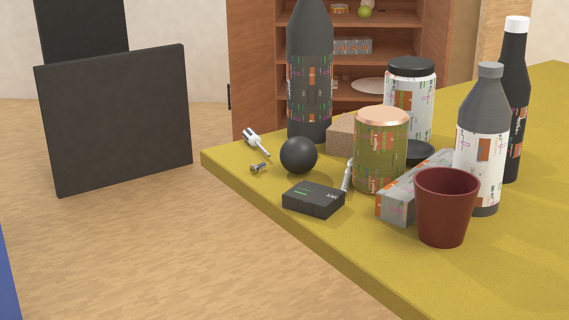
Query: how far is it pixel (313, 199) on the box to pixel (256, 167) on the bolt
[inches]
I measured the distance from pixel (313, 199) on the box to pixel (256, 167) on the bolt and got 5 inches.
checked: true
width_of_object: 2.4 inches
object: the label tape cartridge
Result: 5
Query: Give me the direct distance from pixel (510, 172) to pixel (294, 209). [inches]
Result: 11
